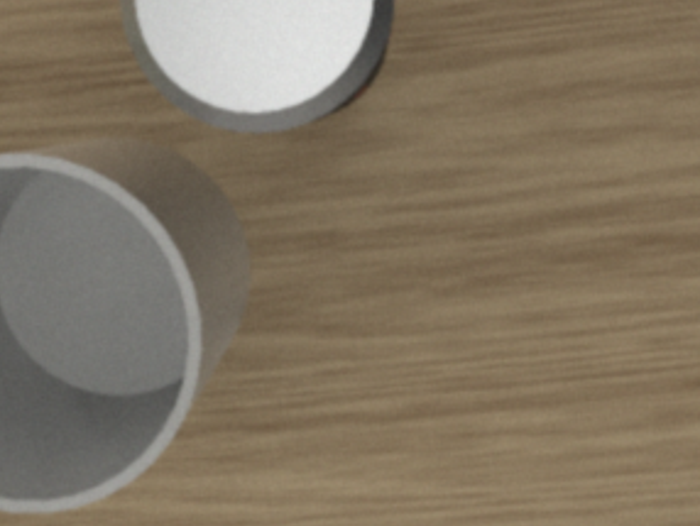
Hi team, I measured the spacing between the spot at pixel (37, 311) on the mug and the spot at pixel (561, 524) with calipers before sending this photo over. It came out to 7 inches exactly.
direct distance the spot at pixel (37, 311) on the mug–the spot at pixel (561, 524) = 7 inches.
